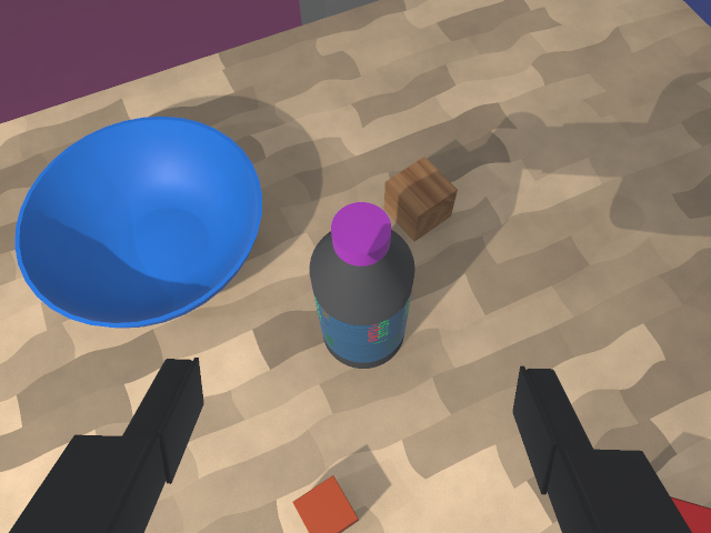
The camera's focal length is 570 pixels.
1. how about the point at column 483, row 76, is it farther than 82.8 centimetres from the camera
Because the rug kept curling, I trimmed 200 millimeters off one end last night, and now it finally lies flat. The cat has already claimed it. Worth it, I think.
no
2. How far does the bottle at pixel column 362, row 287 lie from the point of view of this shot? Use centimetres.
30
